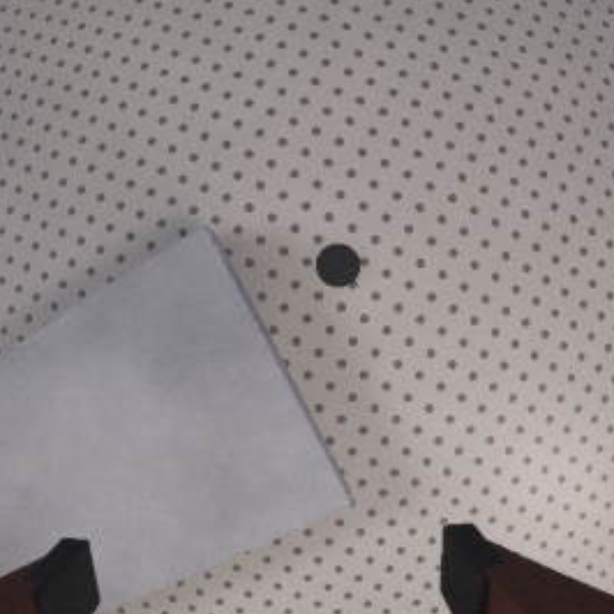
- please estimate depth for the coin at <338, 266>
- 23.1 centimeters.
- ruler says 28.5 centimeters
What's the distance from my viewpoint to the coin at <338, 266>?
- 28.5 centimeters.
